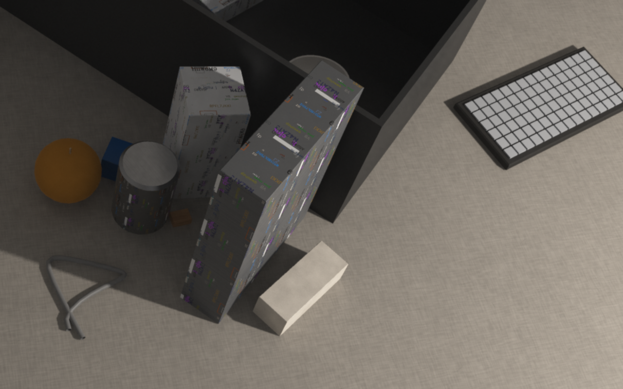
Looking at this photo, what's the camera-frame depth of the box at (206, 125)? 1.2 m
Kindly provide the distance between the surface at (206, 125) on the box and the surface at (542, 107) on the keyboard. 0.616 m
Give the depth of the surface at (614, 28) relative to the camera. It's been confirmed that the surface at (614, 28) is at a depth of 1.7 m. 1.7 m
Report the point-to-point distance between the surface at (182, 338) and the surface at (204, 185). 0.205 m
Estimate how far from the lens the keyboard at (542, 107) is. 1.527 m
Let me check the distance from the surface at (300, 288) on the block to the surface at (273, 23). 0.471 m
